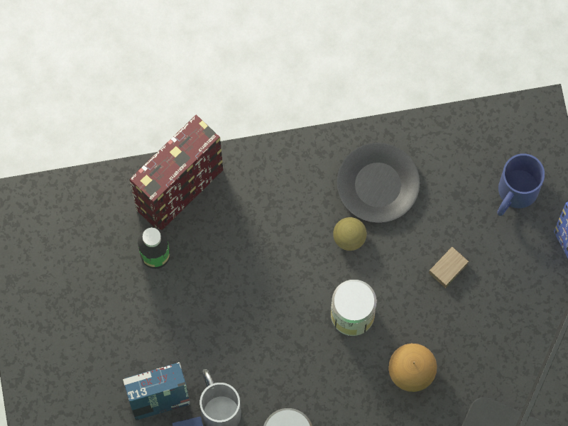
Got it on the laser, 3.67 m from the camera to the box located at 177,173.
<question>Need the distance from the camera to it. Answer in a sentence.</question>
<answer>The box located at 177,173 has a depth from the camera of 3.67 m.</answer>
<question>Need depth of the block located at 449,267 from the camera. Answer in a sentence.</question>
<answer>Seen from the camera, the block located at 449,267 lies at a depth of 3.8 m.</answer>
